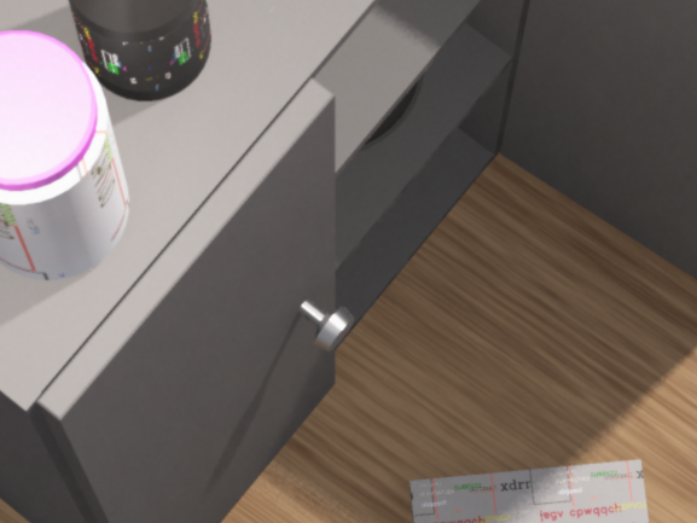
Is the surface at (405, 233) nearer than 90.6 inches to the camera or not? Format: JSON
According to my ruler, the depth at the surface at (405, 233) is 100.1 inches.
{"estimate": false}
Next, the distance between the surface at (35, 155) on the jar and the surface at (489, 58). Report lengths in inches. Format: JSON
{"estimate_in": 34.3}
